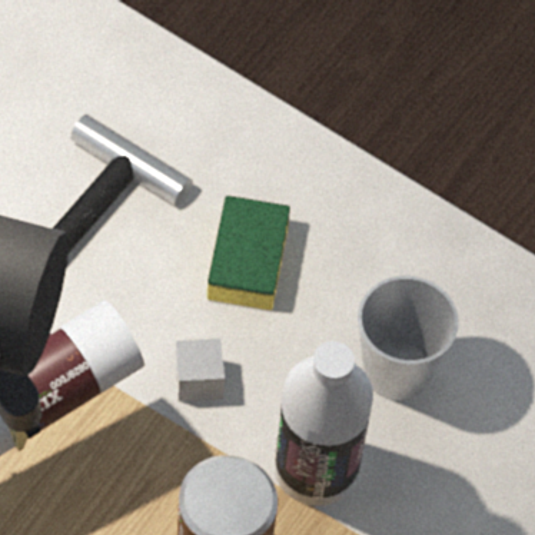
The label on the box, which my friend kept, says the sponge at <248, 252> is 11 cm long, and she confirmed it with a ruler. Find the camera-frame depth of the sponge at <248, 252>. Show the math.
Physical size = 11.0 cm, as given
Opposite edges: (238, 304), (258, 200)
Apparent size = sqrt((258 - 238)^2 + (304 - 200)^2) = 106 px
Focal length: about 2450 px
Distance from the camera = focal length * physical size / apparent size = 2450 * 11.0 / 106 = 254.2 cm
